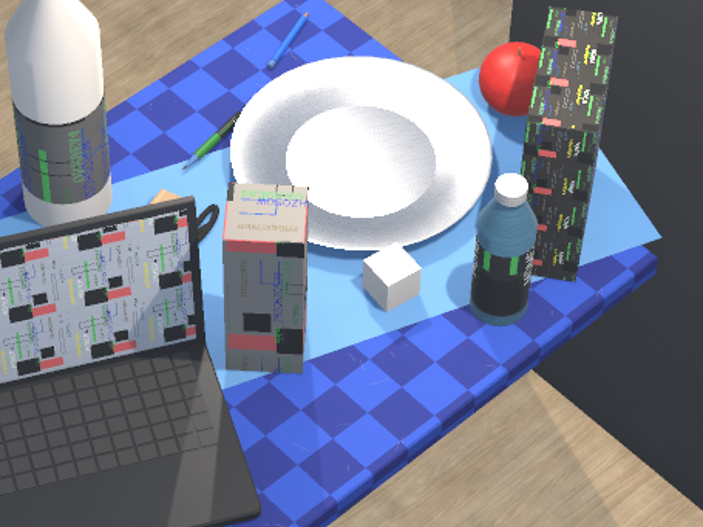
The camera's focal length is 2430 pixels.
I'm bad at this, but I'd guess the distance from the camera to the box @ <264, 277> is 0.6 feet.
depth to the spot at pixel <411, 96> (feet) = 8.3
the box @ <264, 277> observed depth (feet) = 7.2
